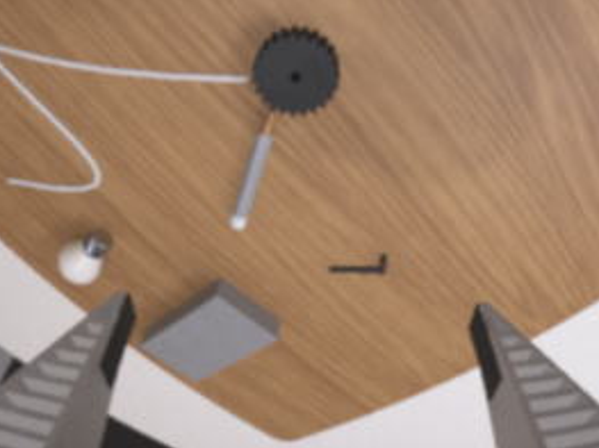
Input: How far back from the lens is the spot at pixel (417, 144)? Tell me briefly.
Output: About 28.7 cm.
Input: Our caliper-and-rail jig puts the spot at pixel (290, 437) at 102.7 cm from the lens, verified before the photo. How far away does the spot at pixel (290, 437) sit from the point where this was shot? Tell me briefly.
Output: 102.7 cm, going by the figure you gave.
